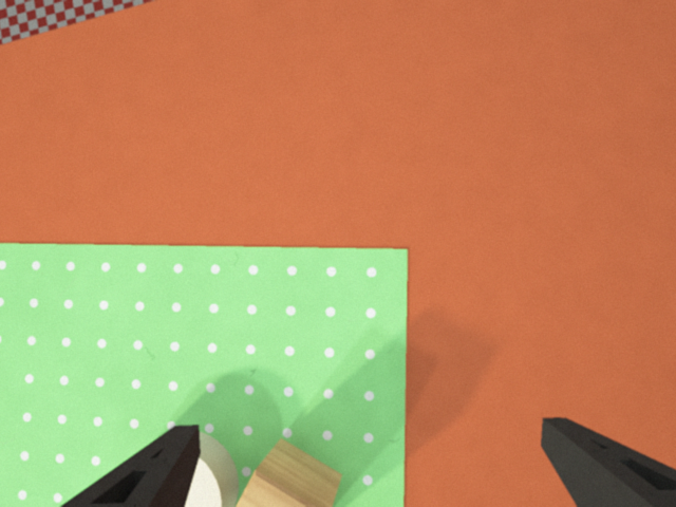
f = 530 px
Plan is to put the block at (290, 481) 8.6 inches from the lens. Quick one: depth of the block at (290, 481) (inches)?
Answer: Close to 8.1 inches.
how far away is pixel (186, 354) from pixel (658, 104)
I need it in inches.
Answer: Roughly 9.5 inches.
